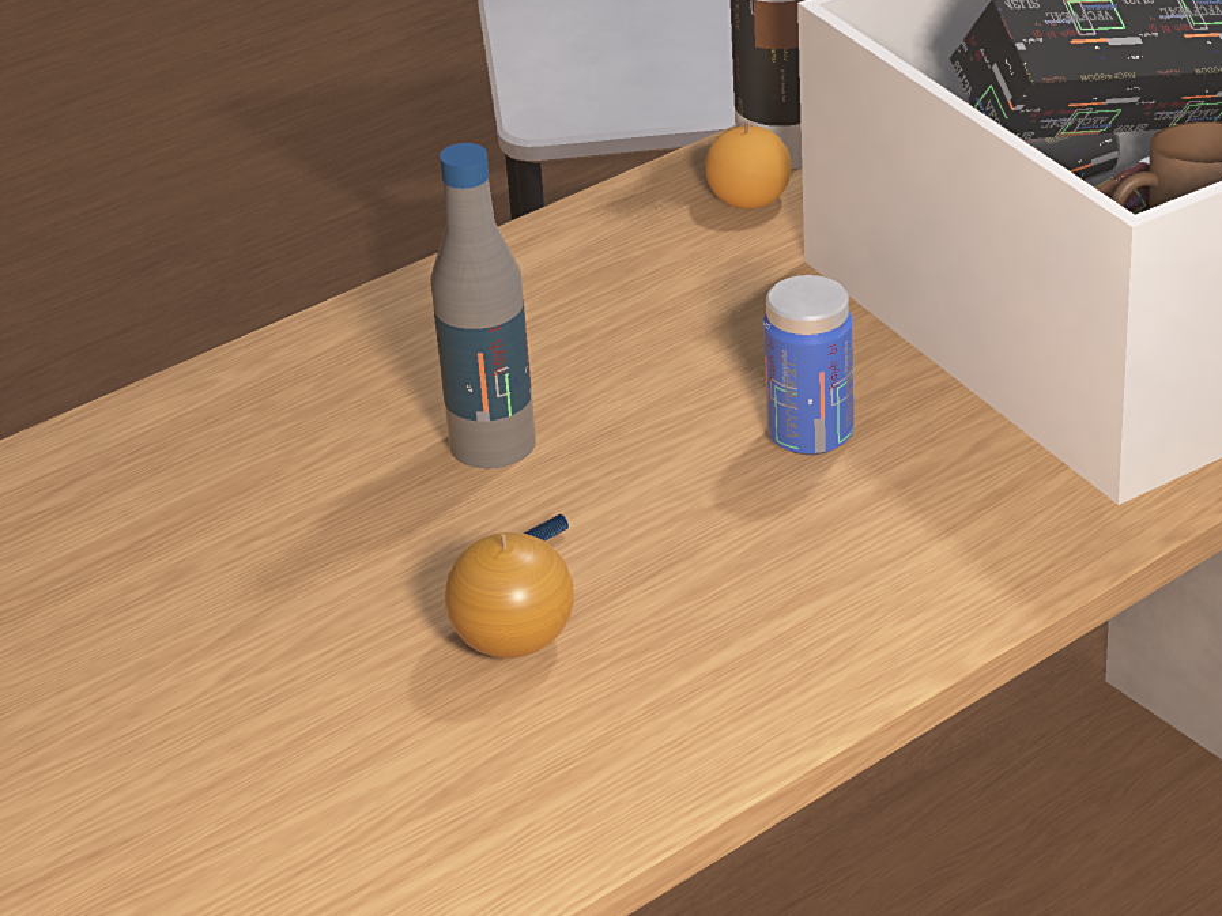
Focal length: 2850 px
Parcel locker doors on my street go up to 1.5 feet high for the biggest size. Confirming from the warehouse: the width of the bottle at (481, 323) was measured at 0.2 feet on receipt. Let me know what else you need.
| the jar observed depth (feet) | 6.6 |
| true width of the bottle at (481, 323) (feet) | 0.2 |
